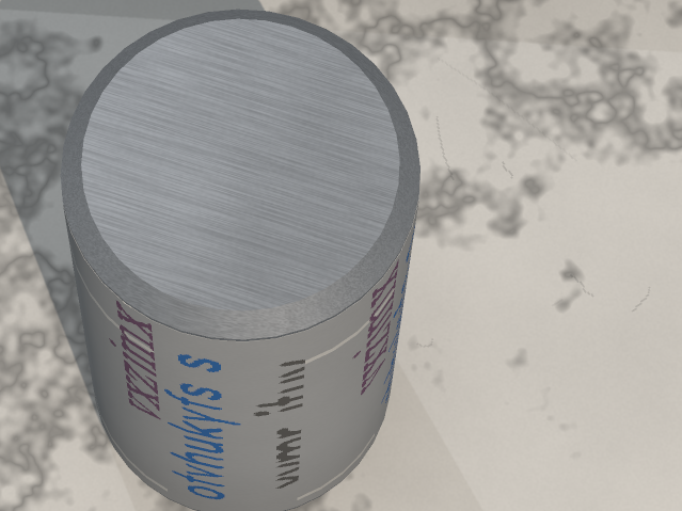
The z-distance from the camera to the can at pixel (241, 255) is 0.49 metres.
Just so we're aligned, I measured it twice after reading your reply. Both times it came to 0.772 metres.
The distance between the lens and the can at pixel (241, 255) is 0.772 metres.
